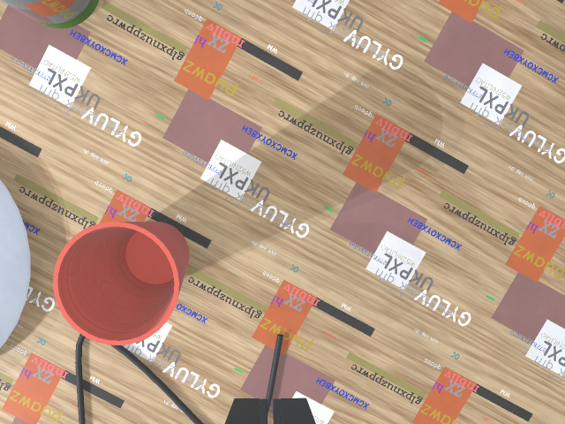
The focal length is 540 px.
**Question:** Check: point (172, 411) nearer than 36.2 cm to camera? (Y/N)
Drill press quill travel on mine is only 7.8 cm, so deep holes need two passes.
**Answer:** N.

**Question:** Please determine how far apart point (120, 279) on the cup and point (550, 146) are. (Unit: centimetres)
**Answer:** 36.3

